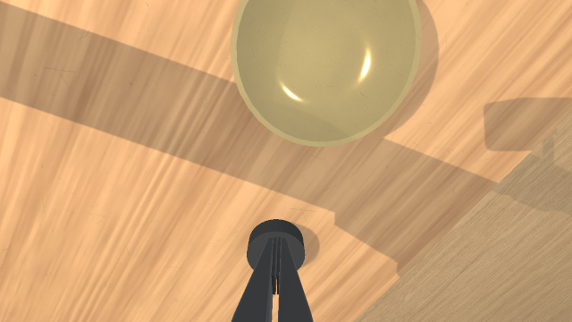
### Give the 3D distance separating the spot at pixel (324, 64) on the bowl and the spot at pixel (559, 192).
1234 mm.

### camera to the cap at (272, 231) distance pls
187 mm.

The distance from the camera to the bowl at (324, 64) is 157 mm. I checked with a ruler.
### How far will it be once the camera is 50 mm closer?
107 mm.

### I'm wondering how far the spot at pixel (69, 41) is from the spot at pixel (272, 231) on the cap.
170 mm.

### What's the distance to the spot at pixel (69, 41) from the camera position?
153 mm.

